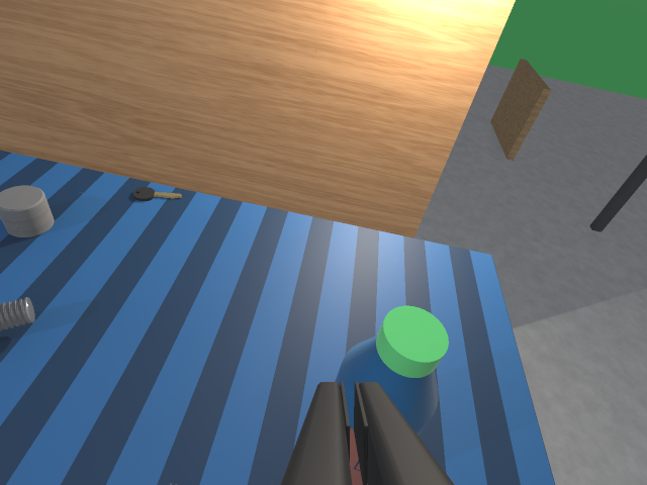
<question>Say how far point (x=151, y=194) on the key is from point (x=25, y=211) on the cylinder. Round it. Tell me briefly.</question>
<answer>That's roughly 12 centimetres.</answer>
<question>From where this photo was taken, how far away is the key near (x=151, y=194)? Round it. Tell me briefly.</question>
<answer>That's 44 centimetres.</answer>
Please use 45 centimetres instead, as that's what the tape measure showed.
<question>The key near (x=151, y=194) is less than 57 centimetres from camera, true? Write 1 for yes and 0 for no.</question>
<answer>1</answer>
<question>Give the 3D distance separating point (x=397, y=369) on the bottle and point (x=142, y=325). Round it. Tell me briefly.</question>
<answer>I get 24 centimetres.</answer>
